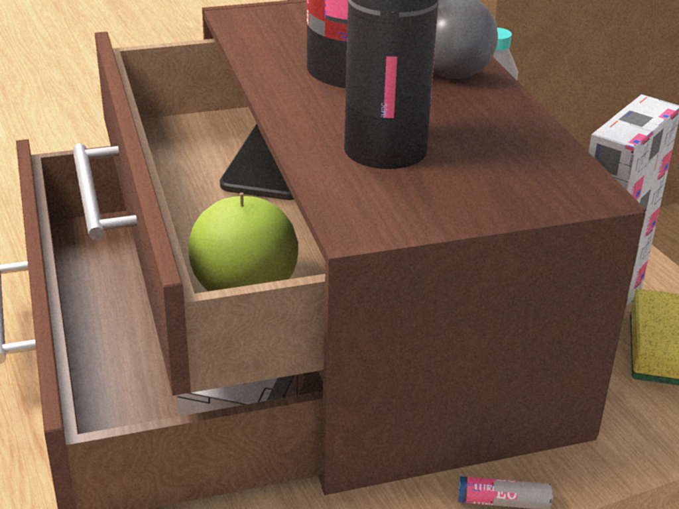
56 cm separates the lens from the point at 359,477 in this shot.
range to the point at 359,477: 56 cm
